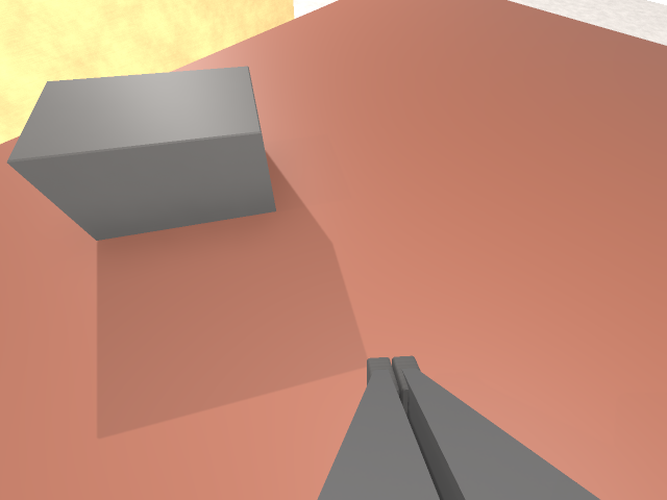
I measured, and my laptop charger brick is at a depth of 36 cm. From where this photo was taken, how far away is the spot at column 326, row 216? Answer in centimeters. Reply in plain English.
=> Measured from the camera, the spot at column 326, row 216 is 23.5 cm away.
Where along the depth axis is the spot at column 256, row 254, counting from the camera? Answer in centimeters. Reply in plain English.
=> The distance between the lens and the spot at column 256, row 254 is 21.2 cm.
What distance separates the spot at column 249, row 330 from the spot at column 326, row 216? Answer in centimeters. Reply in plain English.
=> As the crow flies, the spot at column 249, row 330 to the spot at column 326, row 216 is 10.6 cm.
